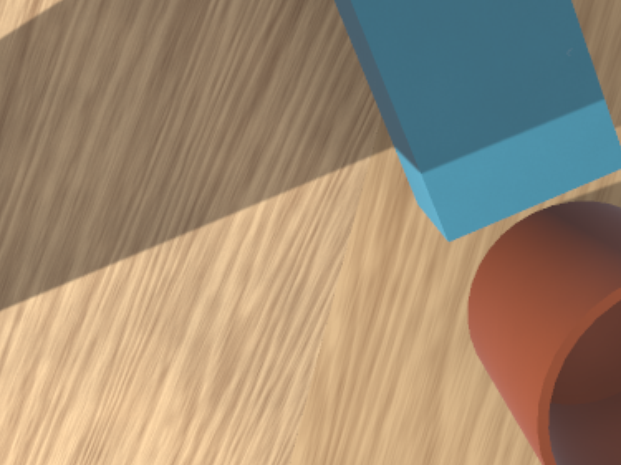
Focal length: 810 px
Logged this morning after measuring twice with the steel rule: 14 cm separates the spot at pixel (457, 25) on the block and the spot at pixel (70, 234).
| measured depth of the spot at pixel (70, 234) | 26 cm |
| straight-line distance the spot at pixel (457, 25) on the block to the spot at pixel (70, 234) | 14 cm |
